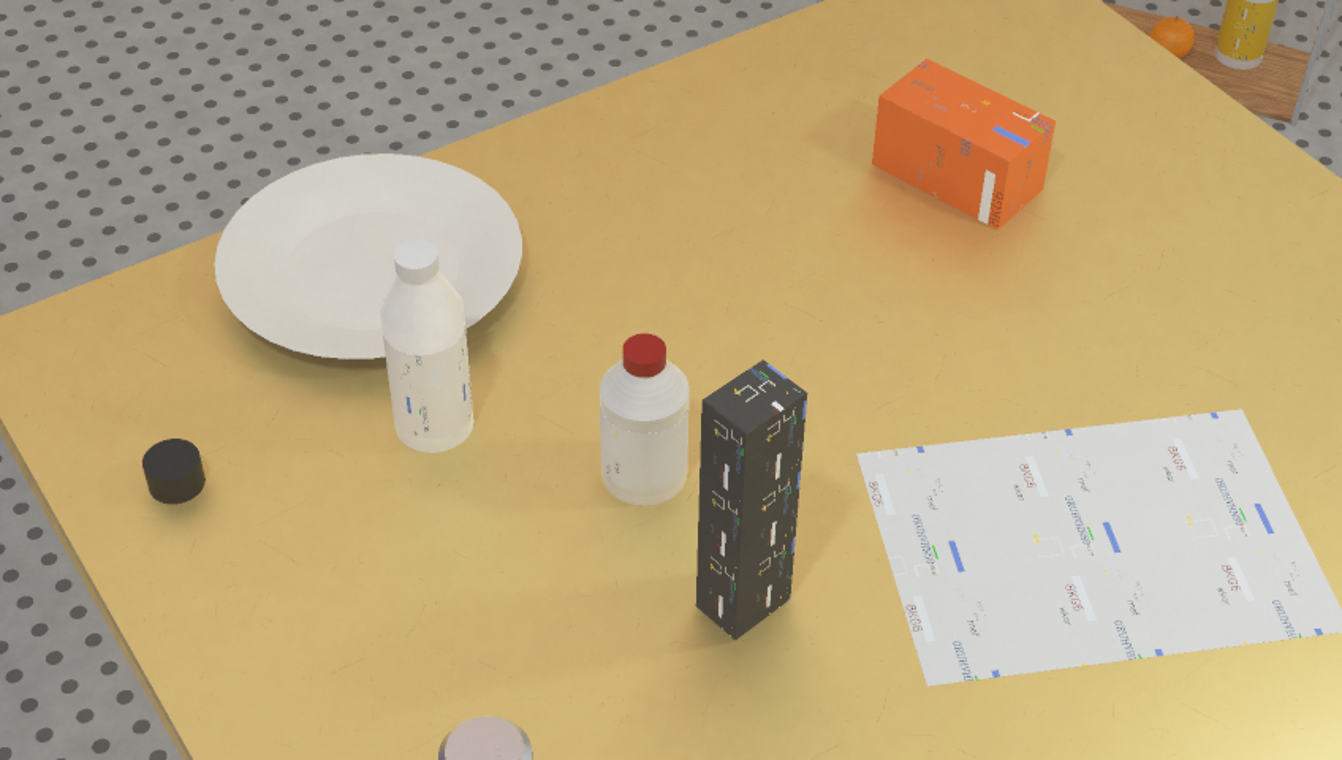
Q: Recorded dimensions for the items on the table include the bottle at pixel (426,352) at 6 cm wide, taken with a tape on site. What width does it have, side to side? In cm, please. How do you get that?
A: Real size = 6.0 cm (as stated)
No estimate is needed, so the answer is 6.0 cm.
